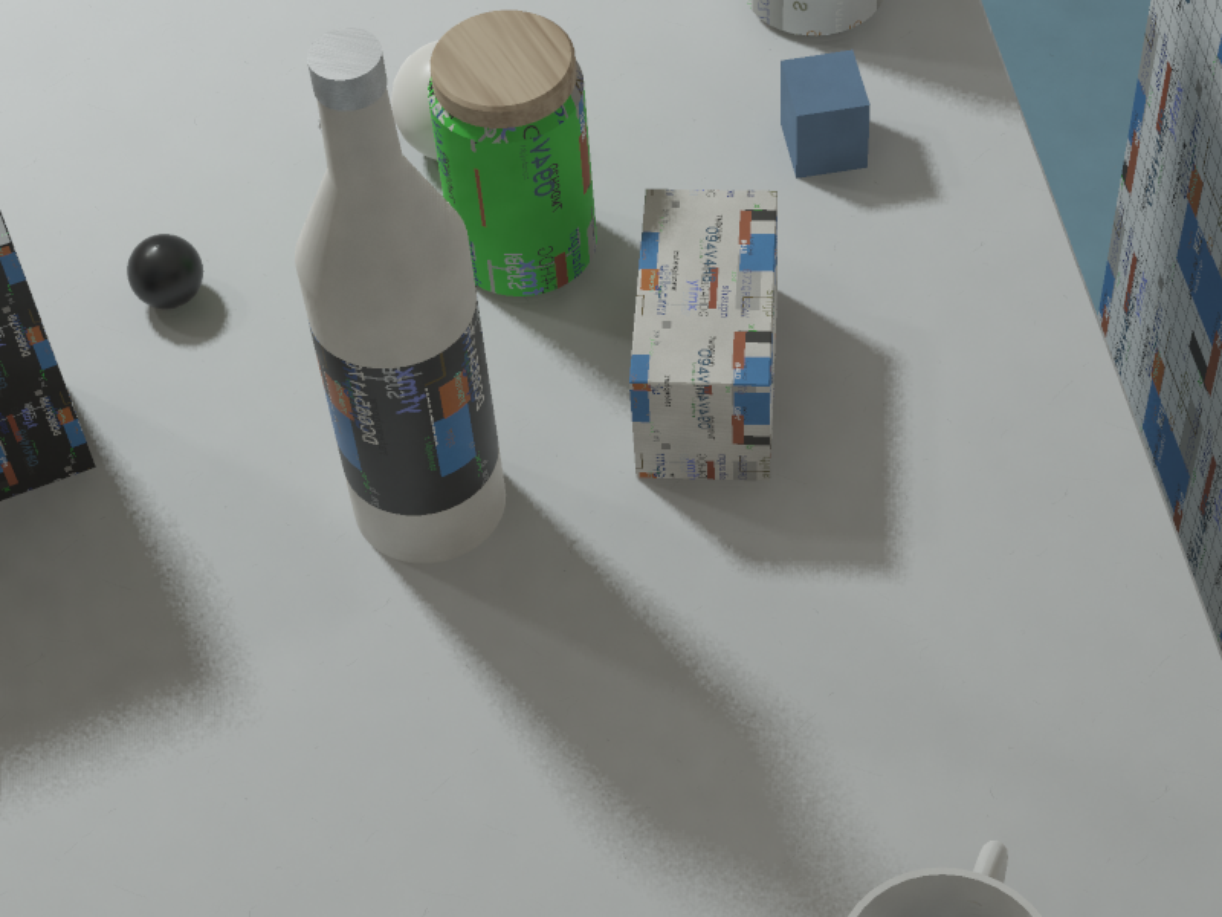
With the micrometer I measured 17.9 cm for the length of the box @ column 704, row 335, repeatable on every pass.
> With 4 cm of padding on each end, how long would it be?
25.9 cm.
